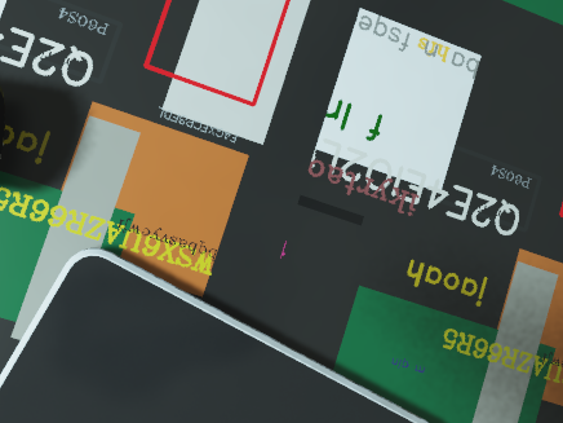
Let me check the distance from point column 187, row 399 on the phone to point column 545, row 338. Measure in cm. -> 13
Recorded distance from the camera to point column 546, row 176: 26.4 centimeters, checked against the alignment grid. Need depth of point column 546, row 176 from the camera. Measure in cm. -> 26.4
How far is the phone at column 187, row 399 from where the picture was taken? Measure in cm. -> 23.1
